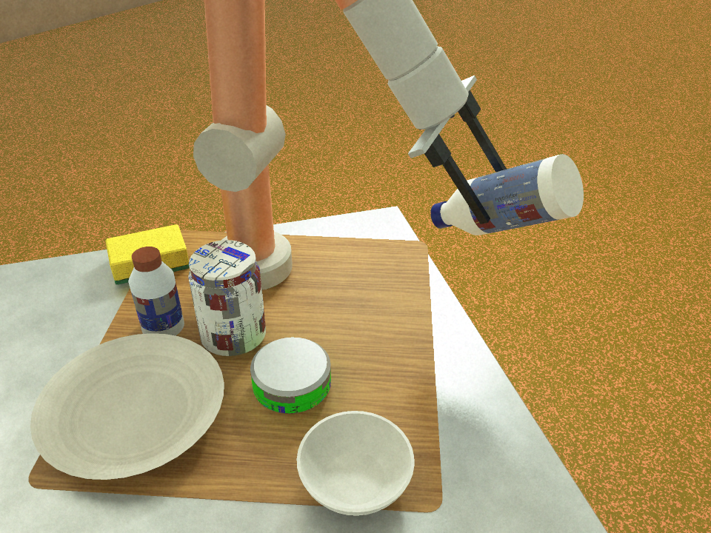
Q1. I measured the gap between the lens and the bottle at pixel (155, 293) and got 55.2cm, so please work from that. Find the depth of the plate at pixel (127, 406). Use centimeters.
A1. Approximately 52cm.

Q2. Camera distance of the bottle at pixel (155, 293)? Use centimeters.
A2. 55.2cm.

